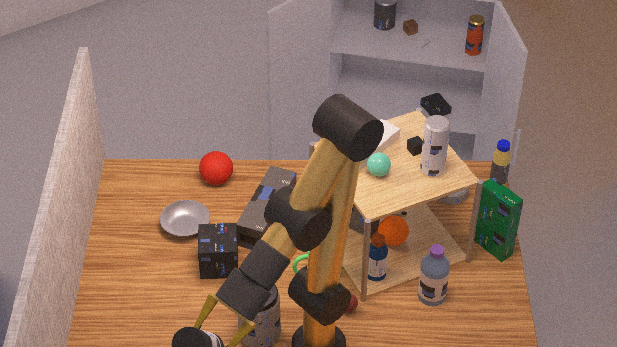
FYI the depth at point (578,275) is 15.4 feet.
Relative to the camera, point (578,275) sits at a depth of 15.4 feet.
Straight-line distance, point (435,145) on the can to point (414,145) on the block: 0.4 feet.
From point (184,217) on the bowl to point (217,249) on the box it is 0.9 feet.
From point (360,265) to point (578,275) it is 6 feet.
